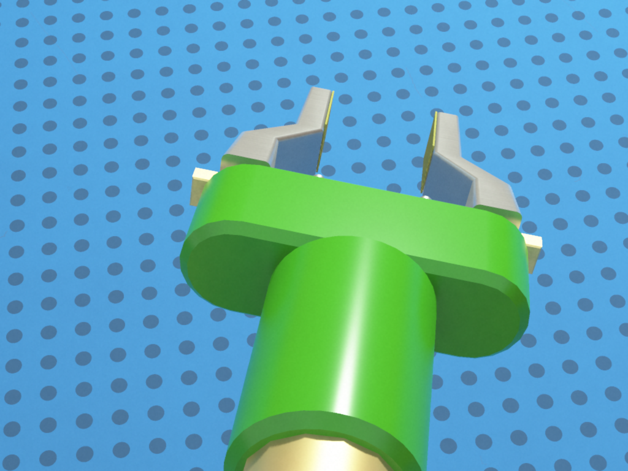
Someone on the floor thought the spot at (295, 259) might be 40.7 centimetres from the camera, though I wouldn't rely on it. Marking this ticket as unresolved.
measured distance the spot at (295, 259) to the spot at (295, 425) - 6.6 centimetres
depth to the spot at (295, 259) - 31.4 centimetres
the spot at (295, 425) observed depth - 26.1 centimetres
